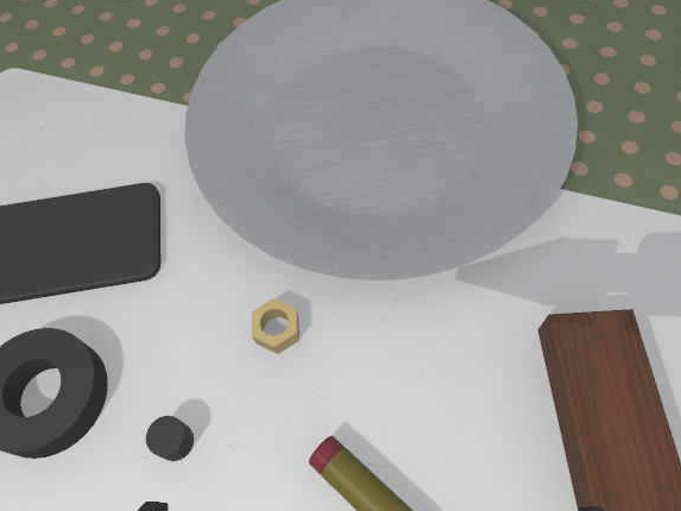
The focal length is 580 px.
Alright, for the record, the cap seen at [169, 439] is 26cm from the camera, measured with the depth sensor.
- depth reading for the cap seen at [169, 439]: 26cm
